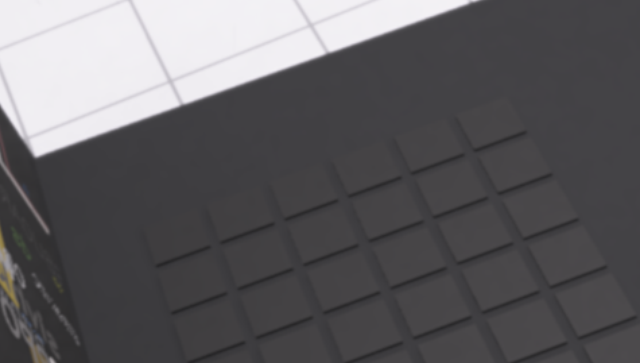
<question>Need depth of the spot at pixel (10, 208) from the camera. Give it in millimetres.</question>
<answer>457</answer>
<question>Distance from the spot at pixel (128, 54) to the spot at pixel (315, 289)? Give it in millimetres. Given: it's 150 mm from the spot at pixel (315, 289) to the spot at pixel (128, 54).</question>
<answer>150</answer>
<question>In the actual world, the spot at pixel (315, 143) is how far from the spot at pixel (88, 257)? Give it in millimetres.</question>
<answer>78</answer>
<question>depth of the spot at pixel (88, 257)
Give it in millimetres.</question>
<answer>527</answer>
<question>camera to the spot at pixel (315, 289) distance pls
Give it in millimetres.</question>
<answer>498</answer>
